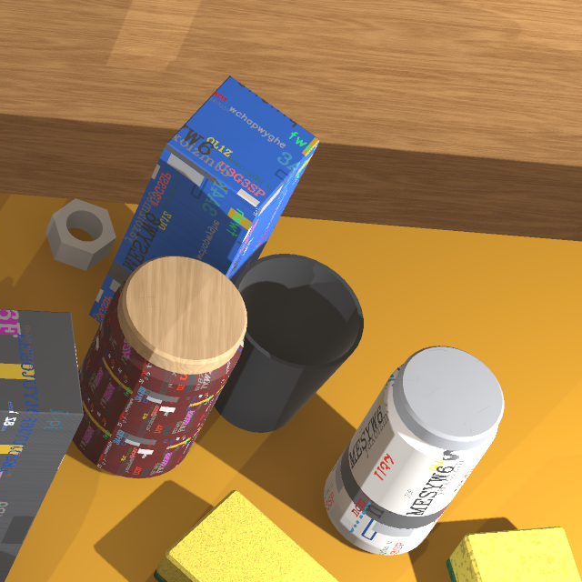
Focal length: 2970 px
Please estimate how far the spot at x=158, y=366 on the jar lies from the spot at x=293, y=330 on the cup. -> Going straight from the spot at x=158, y=366 on the jar to the spot at x=293, y=330 on the cup covers 0.18 m.
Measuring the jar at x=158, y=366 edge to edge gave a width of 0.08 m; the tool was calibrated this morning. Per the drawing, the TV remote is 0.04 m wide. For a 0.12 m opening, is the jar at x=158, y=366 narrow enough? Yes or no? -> Yes
